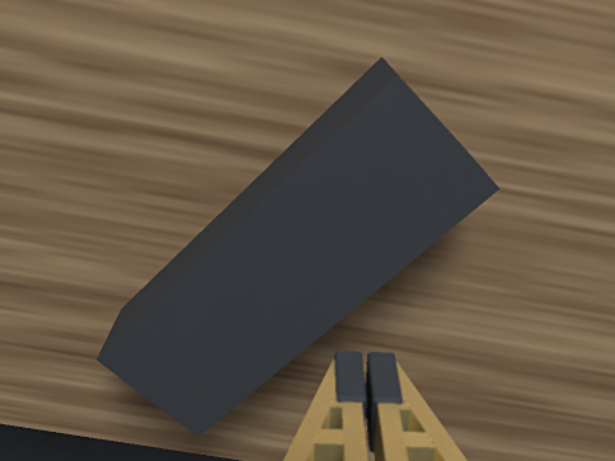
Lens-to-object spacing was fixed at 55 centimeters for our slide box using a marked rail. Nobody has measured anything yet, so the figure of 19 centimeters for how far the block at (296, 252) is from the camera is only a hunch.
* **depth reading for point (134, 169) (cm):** 24
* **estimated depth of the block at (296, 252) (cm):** 21
